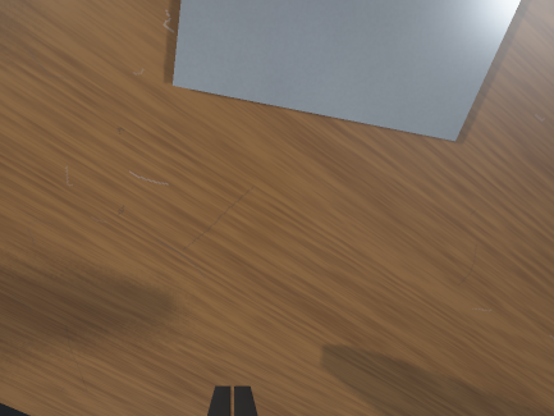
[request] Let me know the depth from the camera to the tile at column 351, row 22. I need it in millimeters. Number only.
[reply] 107
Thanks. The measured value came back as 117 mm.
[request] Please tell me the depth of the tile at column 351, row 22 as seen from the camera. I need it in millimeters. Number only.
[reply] 117
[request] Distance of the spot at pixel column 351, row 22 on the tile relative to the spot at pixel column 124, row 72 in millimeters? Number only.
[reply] 65
